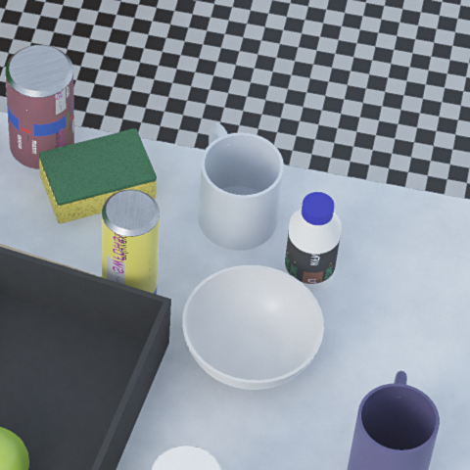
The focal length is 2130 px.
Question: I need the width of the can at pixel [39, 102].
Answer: around 6cm

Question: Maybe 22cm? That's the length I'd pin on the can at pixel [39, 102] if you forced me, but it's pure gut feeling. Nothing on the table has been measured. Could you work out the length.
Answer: around 11cm

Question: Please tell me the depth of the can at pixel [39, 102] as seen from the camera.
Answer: around 205cm

